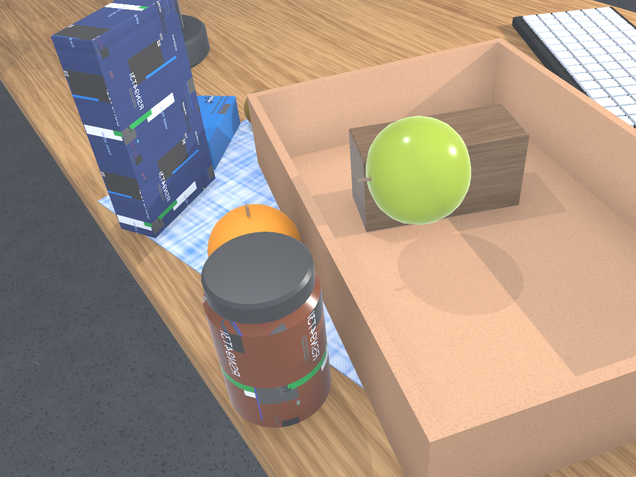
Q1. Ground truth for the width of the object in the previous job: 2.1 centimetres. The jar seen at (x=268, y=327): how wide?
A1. 6.4 centimetres.

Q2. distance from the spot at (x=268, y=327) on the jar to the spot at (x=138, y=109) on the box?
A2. 24.2 centimetres.

